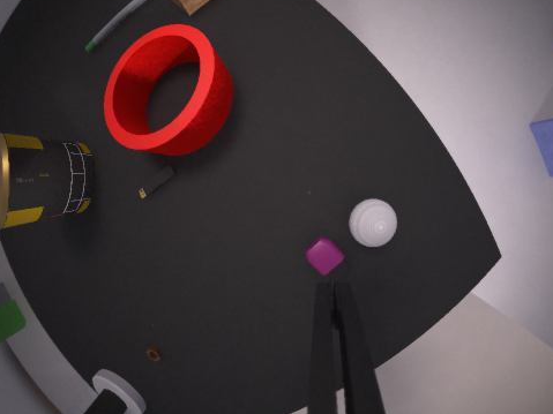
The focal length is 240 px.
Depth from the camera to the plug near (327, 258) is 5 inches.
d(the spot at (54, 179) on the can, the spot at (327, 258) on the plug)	7 inches
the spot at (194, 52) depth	5 inches
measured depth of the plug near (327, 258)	5 inches
